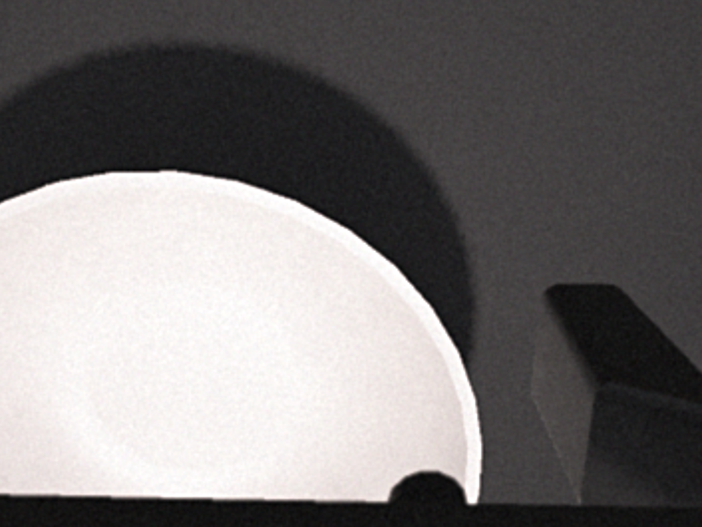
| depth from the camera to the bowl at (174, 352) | 0.247m |
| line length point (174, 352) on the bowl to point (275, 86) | 0.075m |
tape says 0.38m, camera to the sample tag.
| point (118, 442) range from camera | 0.257m |
